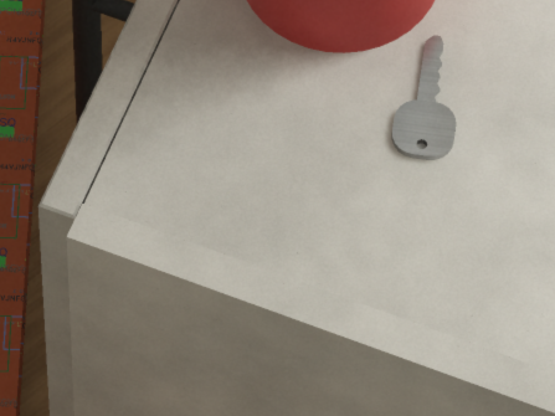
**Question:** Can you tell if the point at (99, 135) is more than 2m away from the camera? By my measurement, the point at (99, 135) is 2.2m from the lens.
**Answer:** yes

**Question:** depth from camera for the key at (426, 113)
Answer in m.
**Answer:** 2.2m

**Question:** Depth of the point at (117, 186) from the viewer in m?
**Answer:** 2.2m

